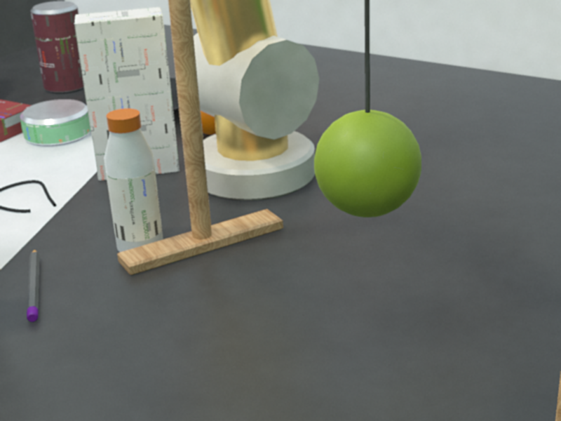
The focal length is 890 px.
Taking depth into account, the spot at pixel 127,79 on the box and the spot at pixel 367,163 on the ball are 50 cm apart.
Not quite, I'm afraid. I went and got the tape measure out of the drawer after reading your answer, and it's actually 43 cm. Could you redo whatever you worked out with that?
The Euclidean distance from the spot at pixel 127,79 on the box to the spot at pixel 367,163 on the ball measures 43 cm.
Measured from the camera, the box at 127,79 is 82 cm away.
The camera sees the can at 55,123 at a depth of 94 cm.
